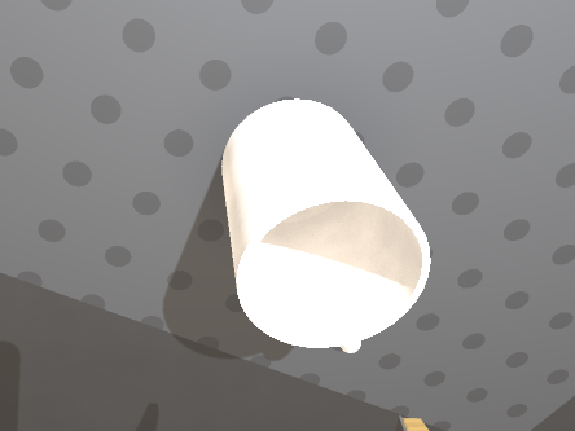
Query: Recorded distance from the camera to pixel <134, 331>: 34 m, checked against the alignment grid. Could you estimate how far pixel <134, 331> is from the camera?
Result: It looks closer to 33.7 cm, so I'd double-check that 34 m.
